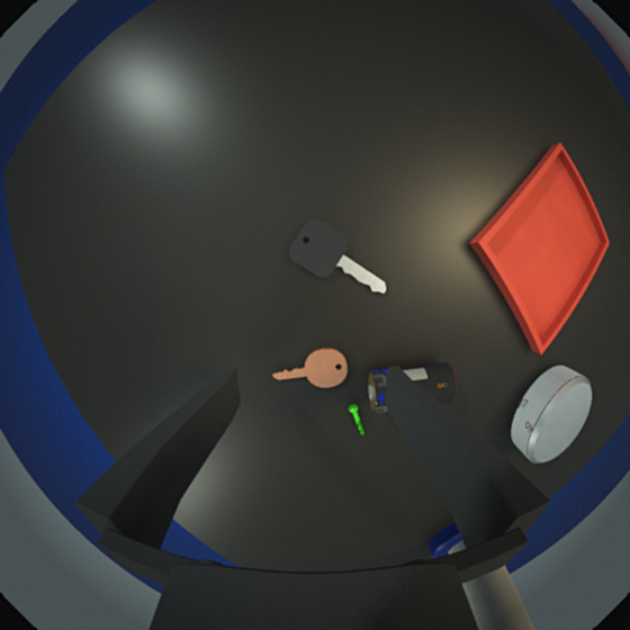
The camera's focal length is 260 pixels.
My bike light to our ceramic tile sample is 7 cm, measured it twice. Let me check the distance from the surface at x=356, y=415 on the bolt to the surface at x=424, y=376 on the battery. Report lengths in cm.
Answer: About 5.3 centimetres
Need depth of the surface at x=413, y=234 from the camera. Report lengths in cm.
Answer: About 14.3 centimetres
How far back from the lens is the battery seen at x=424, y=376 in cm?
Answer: About 13.8 centimetres
